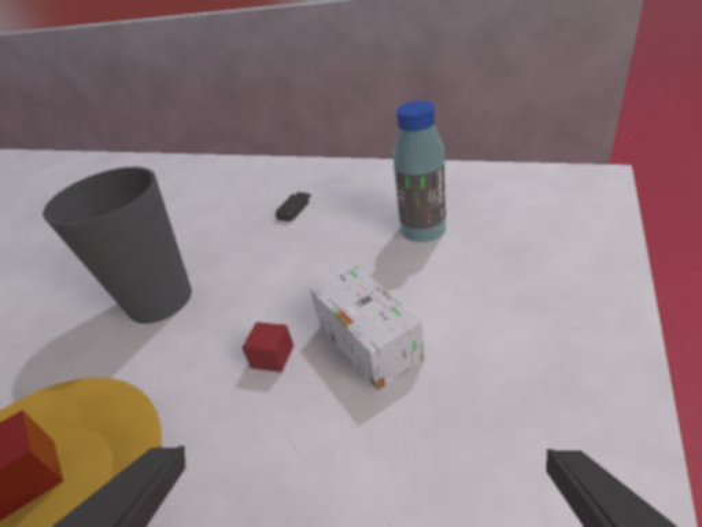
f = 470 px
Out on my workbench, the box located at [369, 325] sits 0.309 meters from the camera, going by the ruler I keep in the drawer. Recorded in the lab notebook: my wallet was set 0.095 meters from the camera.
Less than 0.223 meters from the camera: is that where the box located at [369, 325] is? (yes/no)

No

